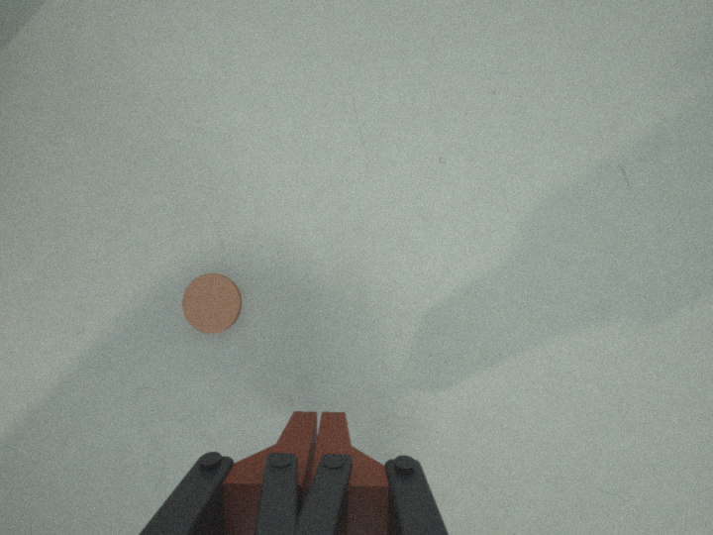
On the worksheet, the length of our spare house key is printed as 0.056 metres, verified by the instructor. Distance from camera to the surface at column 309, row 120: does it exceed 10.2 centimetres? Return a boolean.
true
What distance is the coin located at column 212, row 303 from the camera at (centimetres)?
13.3 centimetres
